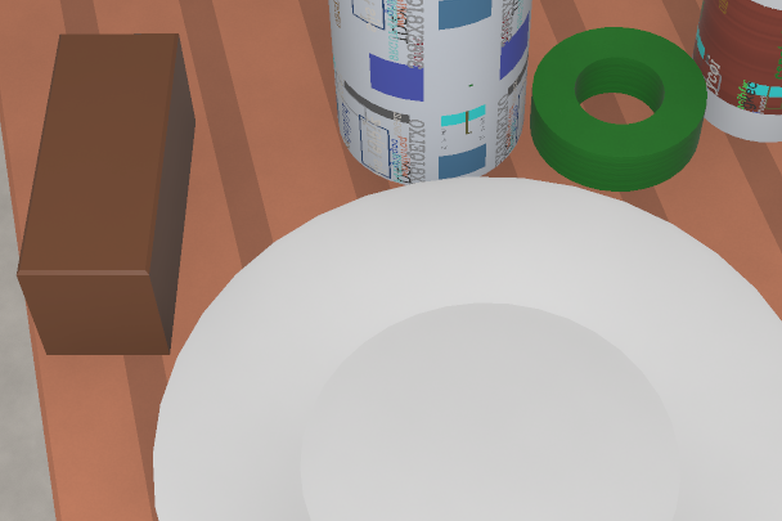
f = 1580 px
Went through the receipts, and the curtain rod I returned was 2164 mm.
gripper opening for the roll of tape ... 60 mm
